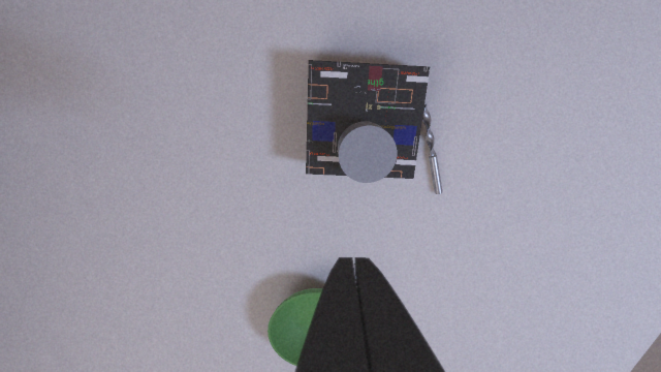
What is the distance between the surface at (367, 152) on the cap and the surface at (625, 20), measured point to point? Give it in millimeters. 317 mm
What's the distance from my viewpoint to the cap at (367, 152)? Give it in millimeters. 288 mm
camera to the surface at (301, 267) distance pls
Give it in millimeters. 422 mm
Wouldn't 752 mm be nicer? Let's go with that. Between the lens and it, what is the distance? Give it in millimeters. 422 mm
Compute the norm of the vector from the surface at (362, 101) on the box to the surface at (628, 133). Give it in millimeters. 332 mm
